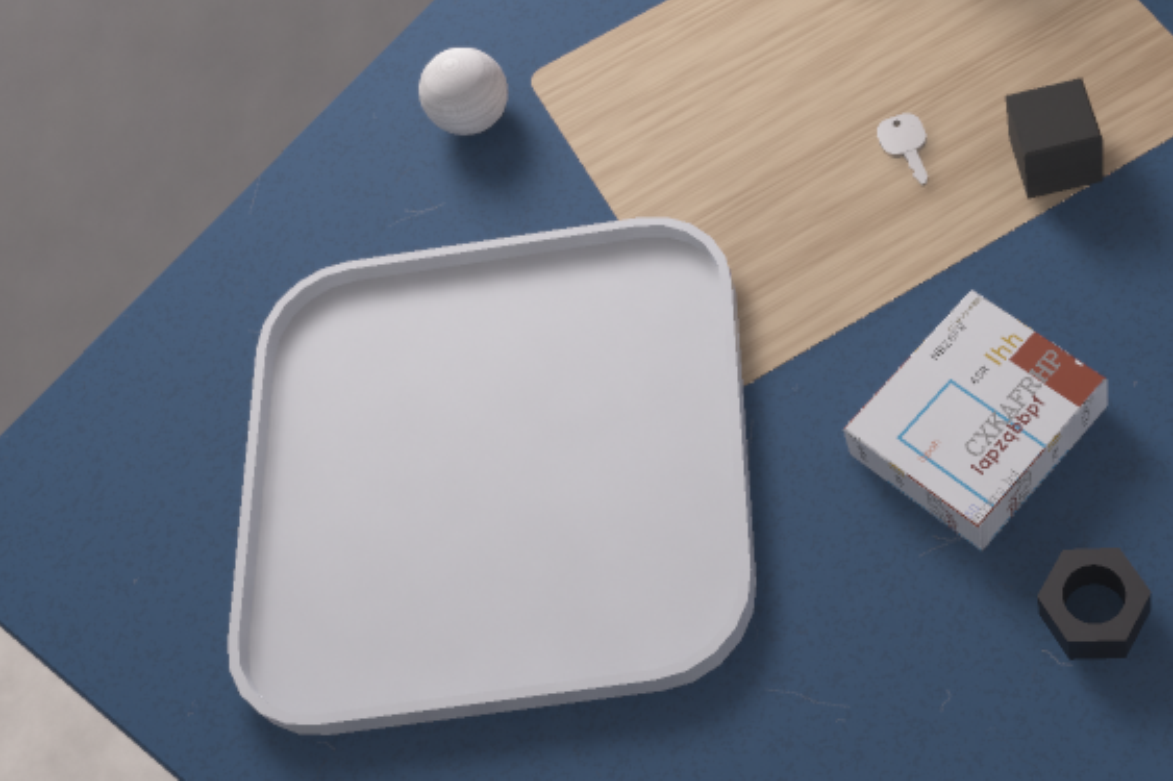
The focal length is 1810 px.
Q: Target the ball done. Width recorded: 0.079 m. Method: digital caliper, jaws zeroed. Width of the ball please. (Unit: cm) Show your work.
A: True size = 7.9 cm (from the question)
Answer: 7.9 cm
